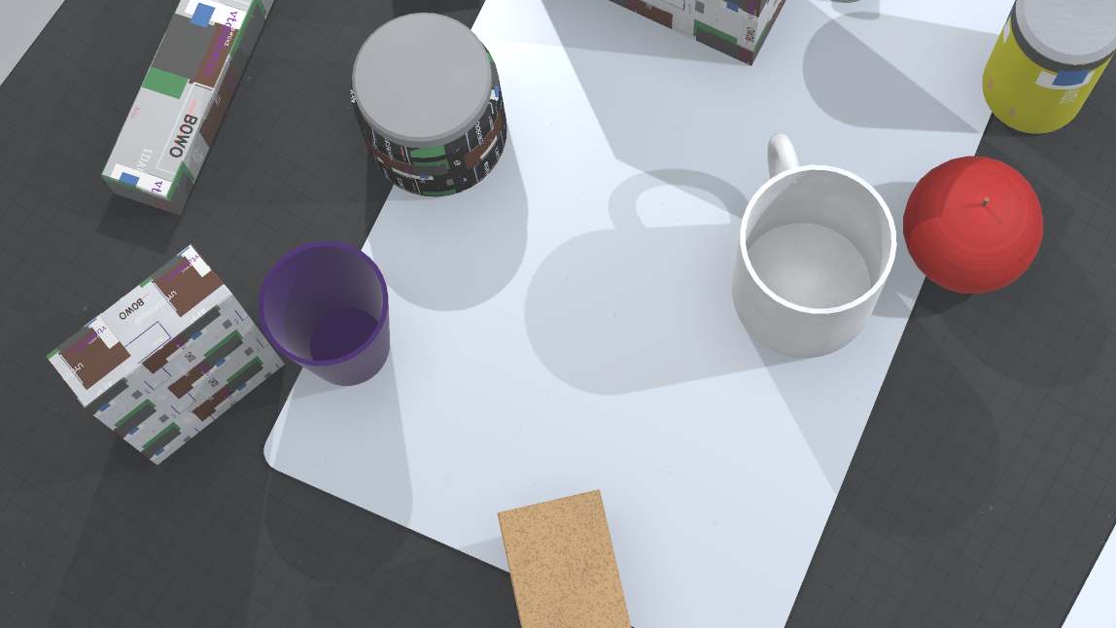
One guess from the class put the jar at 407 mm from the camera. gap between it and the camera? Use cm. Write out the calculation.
Real size ≈ 8.7 cm
Endpoints: (358, 122), (500, 87)
Size in the image = √((500 − 358)² + (122 − 87)²) = 146 px
Focal length ≈ 1900 px
Distance = focal length × real size / size in the image = 1900 × 8.7 / 146 = 113.2 cm
